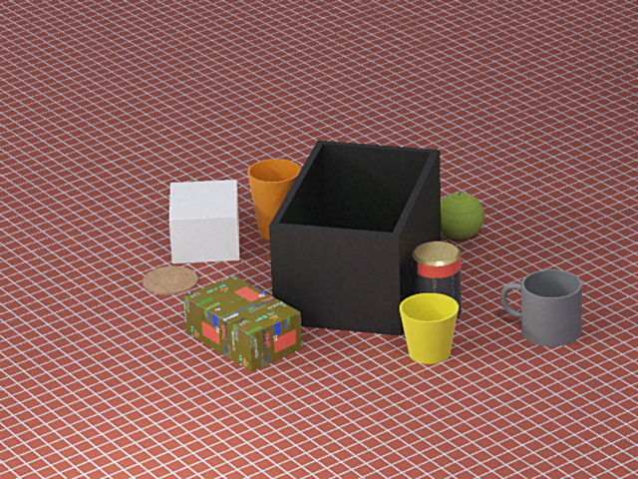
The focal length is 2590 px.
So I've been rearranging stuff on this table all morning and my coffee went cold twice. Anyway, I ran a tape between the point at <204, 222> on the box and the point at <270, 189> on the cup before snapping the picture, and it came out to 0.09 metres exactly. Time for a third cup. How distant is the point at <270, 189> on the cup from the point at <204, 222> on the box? 0.09 metres
